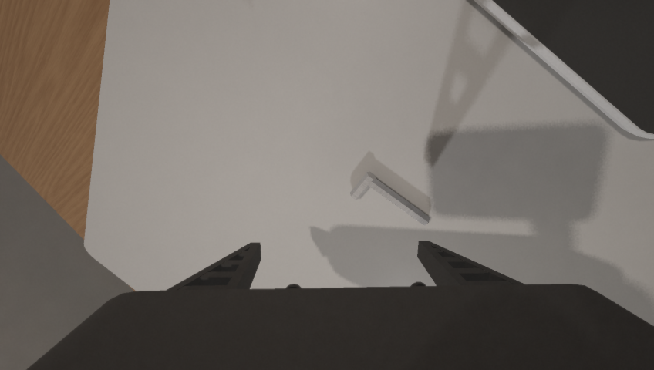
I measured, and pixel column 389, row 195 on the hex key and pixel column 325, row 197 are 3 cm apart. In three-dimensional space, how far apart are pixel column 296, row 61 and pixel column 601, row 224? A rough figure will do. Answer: 12 cm
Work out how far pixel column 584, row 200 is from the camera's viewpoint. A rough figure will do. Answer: The camera is 9 cm from pixel column 584, row 200.
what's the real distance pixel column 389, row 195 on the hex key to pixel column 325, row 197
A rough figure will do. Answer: You said it's 3 cm.
